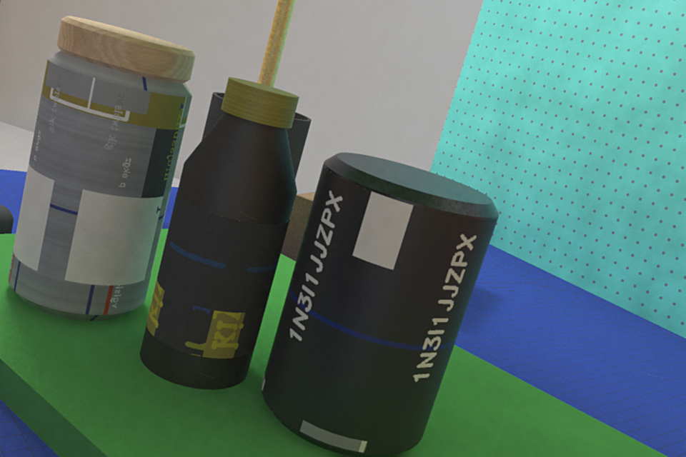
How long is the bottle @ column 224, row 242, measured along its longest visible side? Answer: 12.9 centimetres
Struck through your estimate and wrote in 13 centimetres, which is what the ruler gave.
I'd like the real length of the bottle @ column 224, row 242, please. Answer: 13 centimetres
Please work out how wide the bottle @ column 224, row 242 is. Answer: 4.7 centimetres
